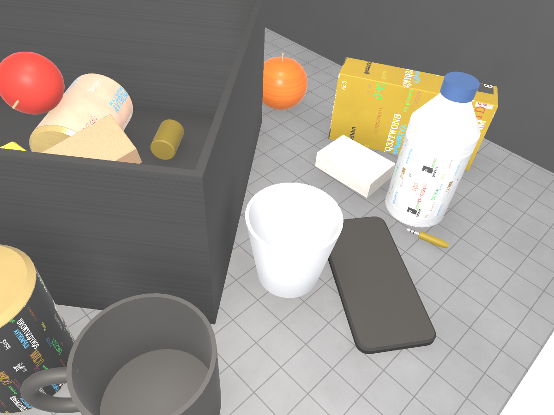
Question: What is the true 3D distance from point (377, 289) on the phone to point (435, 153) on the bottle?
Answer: The distance is about 0.135 meters.

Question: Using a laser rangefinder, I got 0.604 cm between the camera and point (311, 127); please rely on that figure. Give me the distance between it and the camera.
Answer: That 0.604 cm doesn't fit this picture. I'd estimate 0.604 meters.

